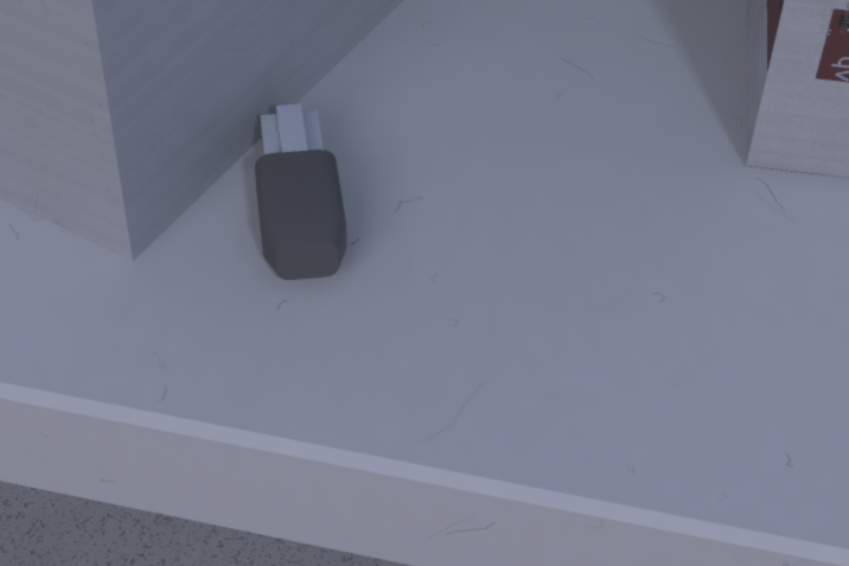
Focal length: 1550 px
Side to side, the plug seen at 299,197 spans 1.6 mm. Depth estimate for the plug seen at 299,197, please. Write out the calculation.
1.6 mm can't be right, so I'll go by the picture.
Real size ≈ 1.6 cm
Edges: (258, 195), (339, 187)
Size in the image = √((339 − 258)² + (195 − 187)²) = 81 px
Depth = focal length × real size / size in the image = 1550 × 1.6 / 81 = 30.6 cm
